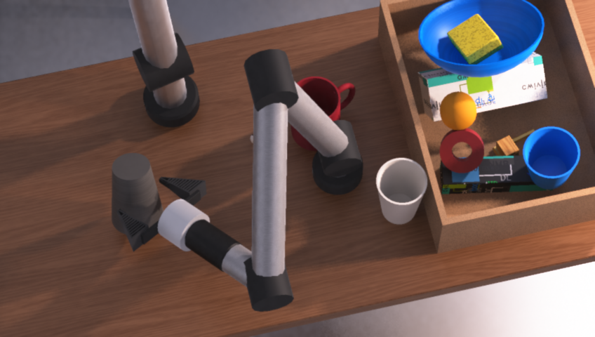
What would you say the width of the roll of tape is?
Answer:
It's about 0.07m across.
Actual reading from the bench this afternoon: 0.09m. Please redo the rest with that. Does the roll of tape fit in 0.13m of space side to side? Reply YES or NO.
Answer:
YES.
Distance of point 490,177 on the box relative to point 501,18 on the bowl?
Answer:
I get 0.35m.
